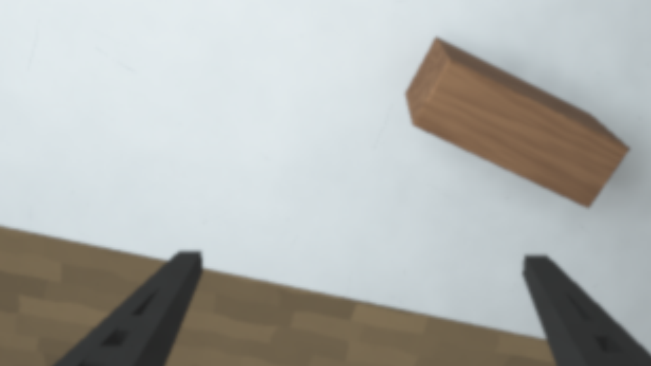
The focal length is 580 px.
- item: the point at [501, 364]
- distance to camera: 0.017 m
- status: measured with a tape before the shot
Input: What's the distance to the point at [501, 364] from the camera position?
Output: About 1.421 m, going by the photo. Is 0.017 m a typo?
